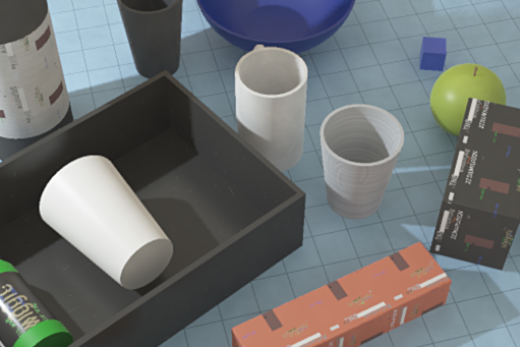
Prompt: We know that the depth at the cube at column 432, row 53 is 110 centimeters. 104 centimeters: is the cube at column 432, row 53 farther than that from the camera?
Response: Yes.

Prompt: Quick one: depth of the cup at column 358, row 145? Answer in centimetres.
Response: 98

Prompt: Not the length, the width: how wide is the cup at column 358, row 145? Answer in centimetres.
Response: 7

